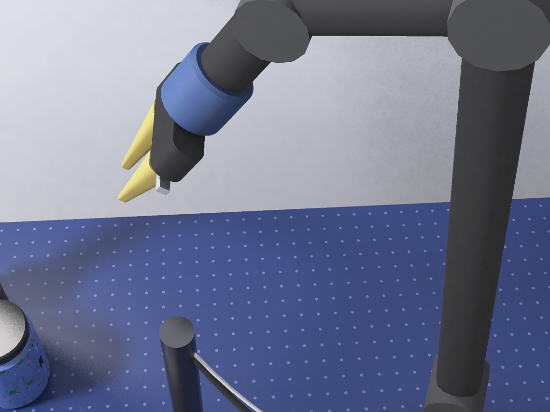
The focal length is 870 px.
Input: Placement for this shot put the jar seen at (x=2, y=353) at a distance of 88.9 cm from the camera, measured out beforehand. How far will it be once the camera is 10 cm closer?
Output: 78.9 cm
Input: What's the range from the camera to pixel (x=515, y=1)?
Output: Approximately 43.1 cm
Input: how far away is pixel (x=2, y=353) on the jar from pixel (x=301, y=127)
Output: Approximately 73.7 cm
